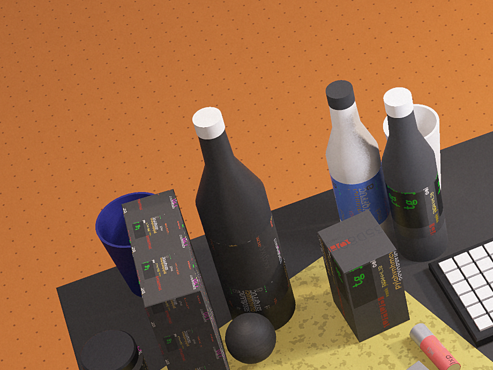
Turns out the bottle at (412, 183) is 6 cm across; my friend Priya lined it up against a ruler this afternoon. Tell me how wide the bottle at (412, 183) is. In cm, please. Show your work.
True span: about 6.0 cm, as given
No estimate is needed, so the answer is 6.0 cm.
